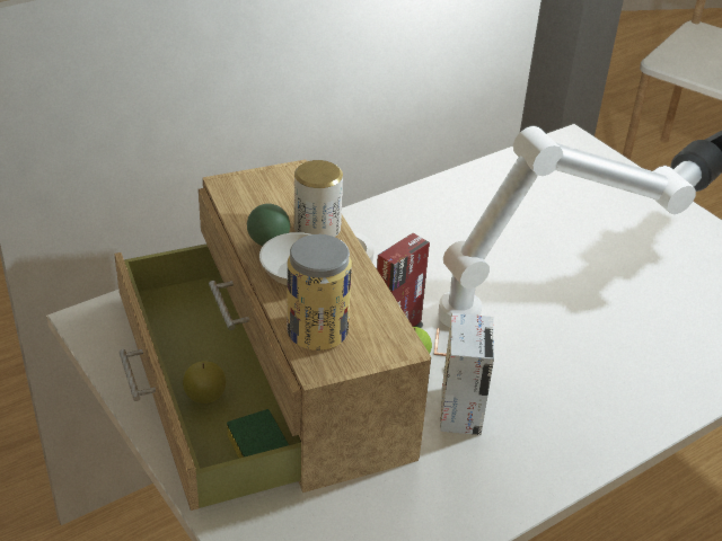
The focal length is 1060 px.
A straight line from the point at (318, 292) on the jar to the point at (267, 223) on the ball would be 0.24 m long.
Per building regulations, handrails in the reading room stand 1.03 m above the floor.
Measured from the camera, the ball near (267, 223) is 1.59 m away.
